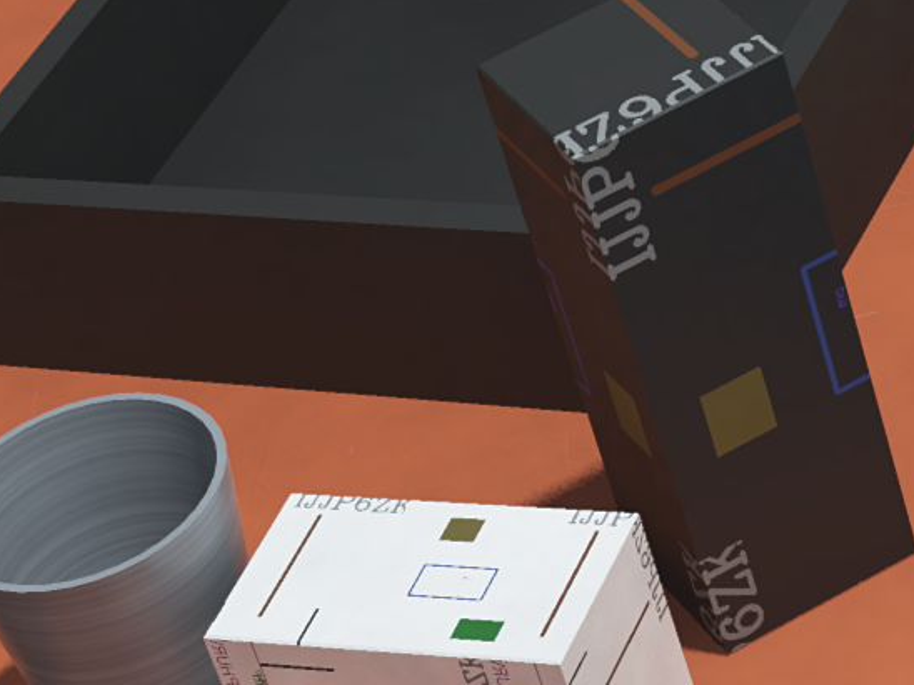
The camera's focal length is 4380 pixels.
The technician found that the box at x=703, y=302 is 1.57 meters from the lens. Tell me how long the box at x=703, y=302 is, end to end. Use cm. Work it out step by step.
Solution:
Depth = 157.0 cm (from the question)
Endpoints: (609, 0), (806, 611)
Size in pixels = sqrt((806 - 609)^2 + (611 - 0)^2) = 642 px
Real size = depth * size in pixels / focal length = 157.0 * 642 / 4380 = 23.0 cm
